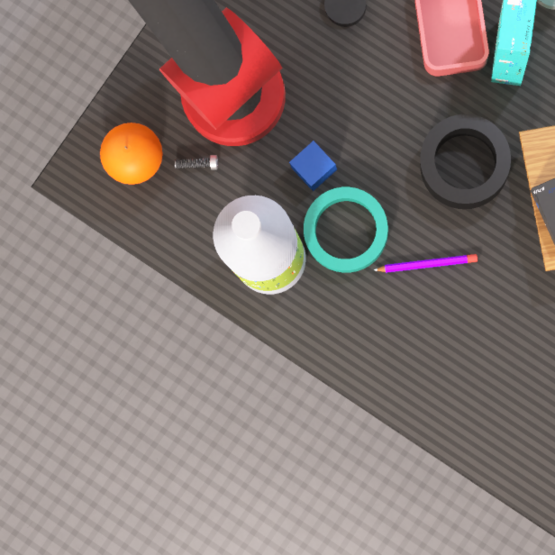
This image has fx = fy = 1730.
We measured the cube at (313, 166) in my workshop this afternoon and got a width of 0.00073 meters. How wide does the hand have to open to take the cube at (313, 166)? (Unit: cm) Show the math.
0.00073 meters can't be right, so I'll go by the picture.
Depth ≈ 212.6 cm
Endpoints: (301, 177), (325, 154)
Size in the image = √((325 - 301)² + (177 - 154)²) = 33 px
True size = depth × size in the image / focal length = 212.6 × 33 / 1730 = 4.1 cm
